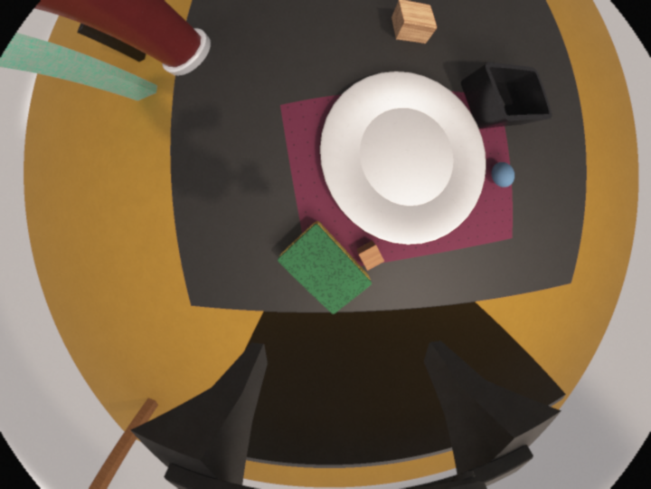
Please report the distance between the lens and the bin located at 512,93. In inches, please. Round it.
10 inches

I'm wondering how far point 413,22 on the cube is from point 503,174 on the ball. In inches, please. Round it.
10 inches

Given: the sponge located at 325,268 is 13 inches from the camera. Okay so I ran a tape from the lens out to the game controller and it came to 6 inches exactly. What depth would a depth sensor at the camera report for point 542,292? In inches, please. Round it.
57 inches

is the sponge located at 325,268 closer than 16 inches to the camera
yes

